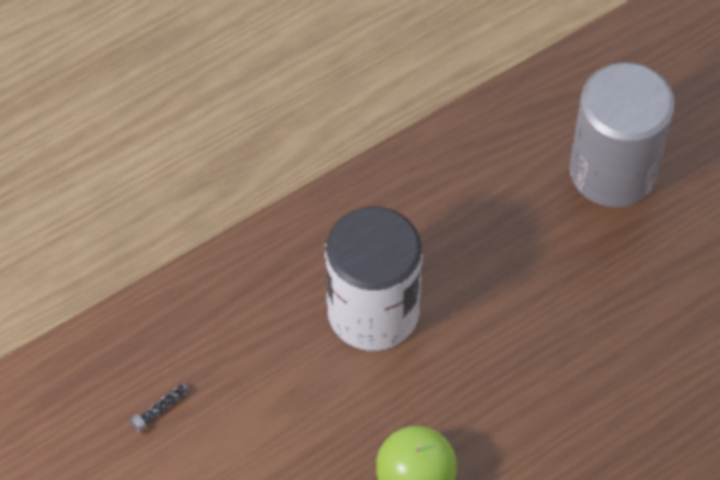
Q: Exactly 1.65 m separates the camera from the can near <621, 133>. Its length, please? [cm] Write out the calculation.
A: Distance from the camera ≈ 165.0 cm, as given
Edges: (609, 206), (634, 63)
Apparent size = sqrt((634 - 609)^2 + (206 - 63)^2) = 145 px
Focal length ≈ 2020 px
Physical size = distance from the camera * apparent size / focal length = 165.0 * 145 / 2020 = 11.8 cm
